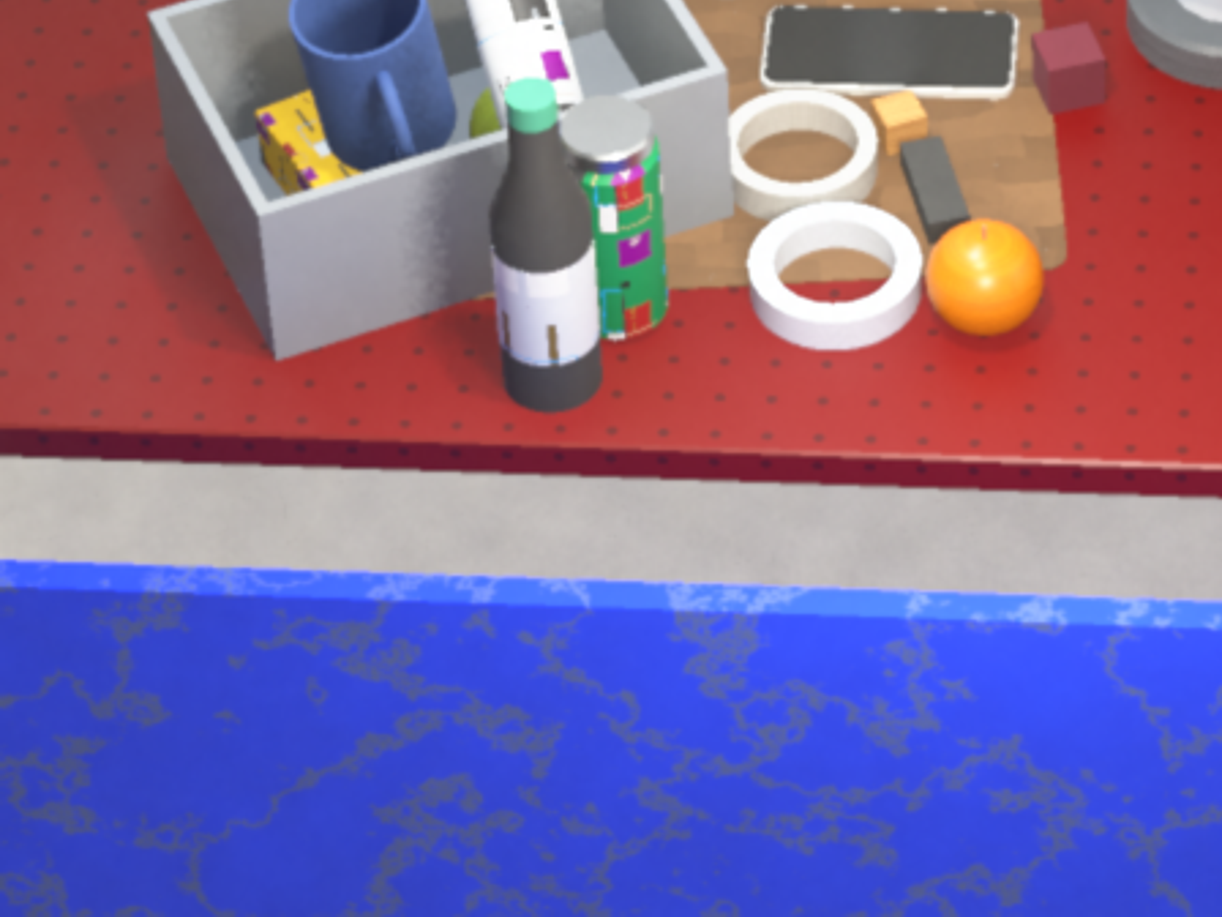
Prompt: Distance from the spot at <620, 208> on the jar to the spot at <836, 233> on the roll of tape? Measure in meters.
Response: about 0.18 m

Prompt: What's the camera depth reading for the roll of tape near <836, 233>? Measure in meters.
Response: about 3.85 m

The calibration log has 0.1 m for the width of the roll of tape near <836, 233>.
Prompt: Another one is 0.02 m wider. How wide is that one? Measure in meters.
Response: 0.12 m

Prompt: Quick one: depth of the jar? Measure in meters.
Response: about 3.62 m

